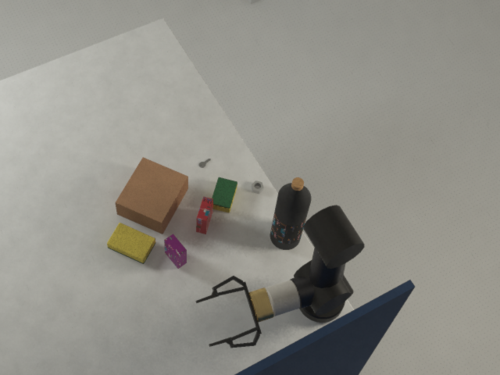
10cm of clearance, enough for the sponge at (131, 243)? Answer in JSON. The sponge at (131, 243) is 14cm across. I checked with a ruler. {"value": false}
